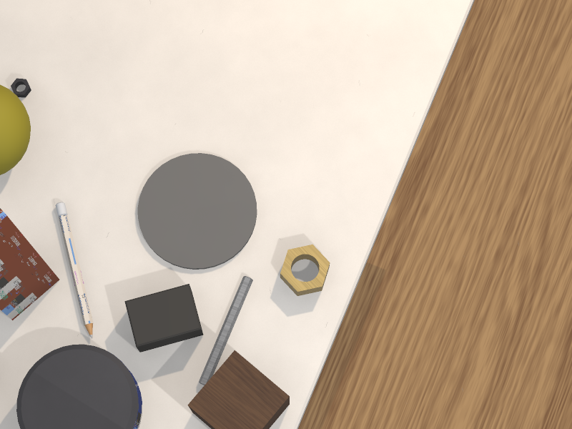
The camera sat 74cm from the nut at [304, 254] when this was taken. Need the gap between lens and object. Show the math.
Depth ≈ 74.0 cm (as stated)
No estimate is needed, so the answer is 74.0 cm.
